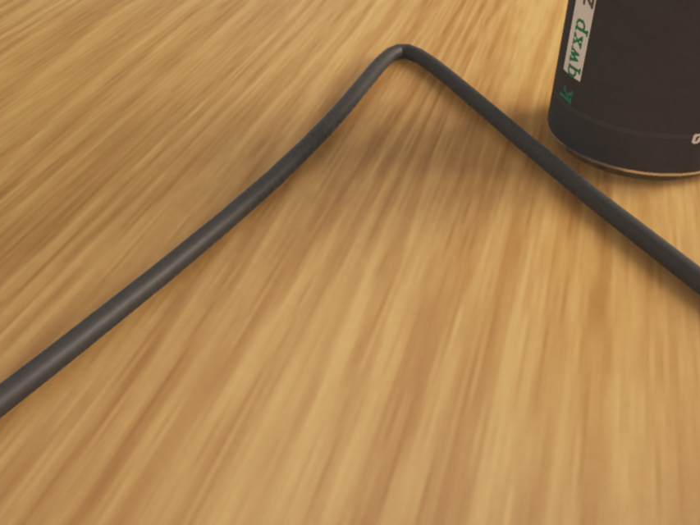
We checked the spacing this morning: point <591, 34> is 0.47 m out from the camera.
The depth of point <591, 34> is 0.47 m.
